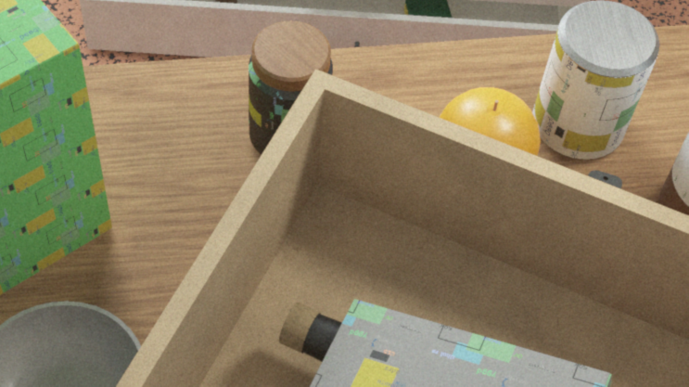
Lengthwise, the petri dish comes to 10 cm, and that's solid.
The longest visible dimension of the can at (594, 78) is 12.5 cm.
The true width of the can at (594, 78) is 7.1 cm.
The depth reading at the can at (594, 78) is 86.8 cm.
